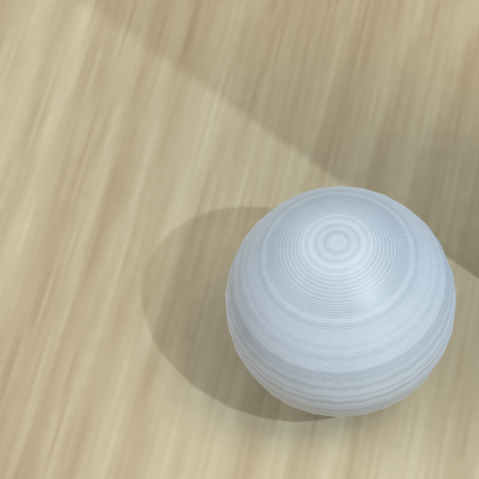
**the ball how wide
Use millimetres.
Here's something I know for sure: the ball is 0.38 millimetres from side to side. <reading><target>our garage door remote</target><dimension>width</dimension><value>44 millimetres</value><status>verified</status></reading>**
I think there's been a mix-up: it looks like 55 millimetres, not 0.38 millimetres.

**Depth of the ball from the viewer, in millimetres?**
416 millimetres

